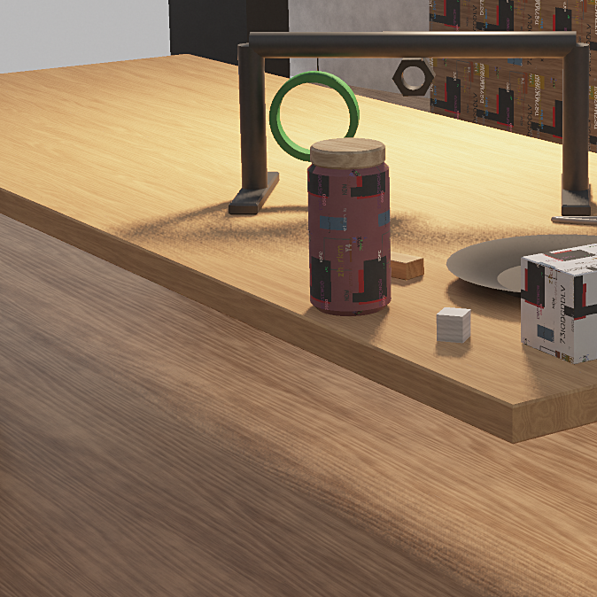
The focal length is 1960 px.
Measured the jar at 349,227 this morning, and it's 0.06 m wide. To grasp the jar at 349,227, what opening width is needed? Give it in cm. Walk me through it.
True size ≈ 6.0 cm, as given
No estimate is needed, so the answer is 6.0 cm.
